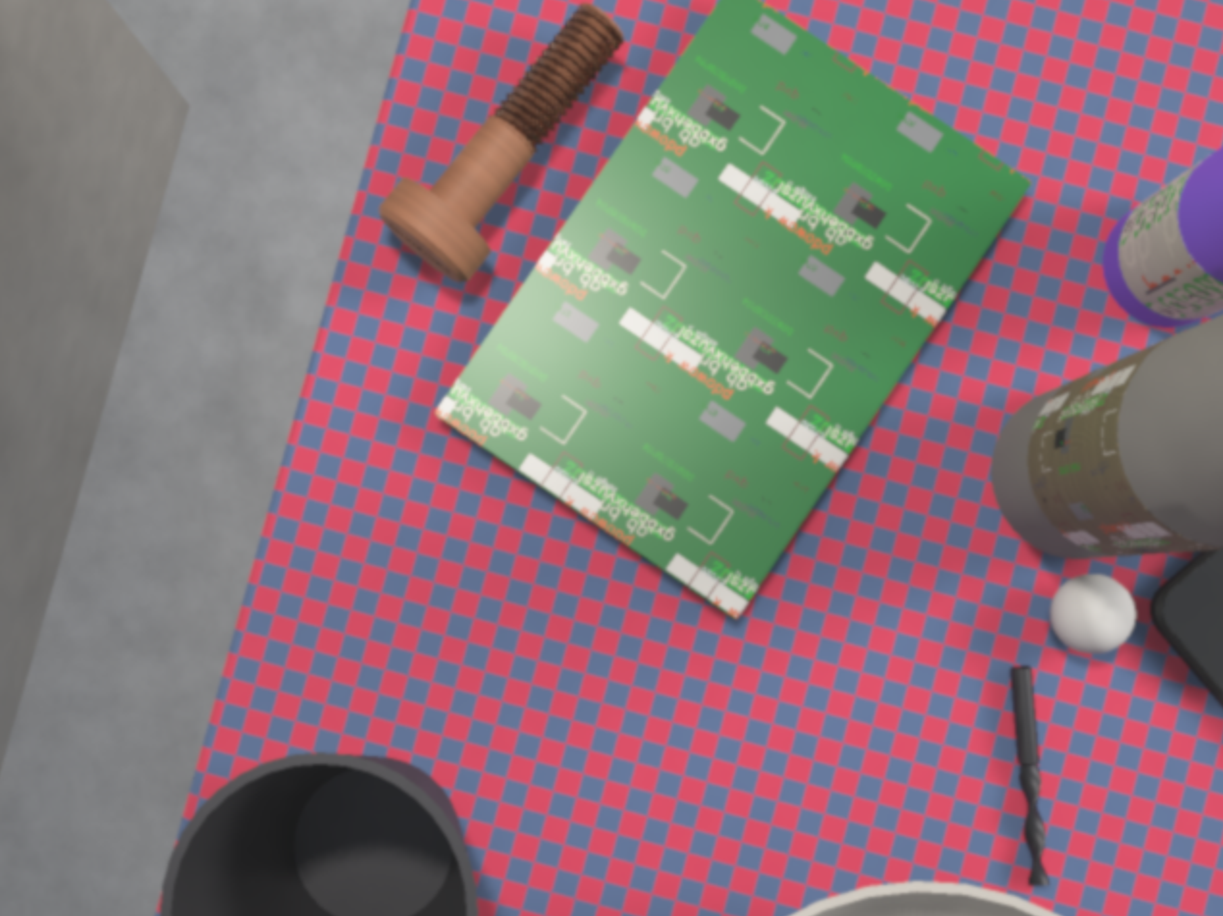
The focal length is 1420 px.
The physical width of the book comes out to 0.123 meters.
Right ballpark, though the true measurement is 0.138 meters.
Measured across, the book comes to 0.138 meters.
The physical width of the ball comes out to 0.029 meters.
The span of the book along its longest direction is 0.202 meters.
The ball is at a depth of 0.518 meters.
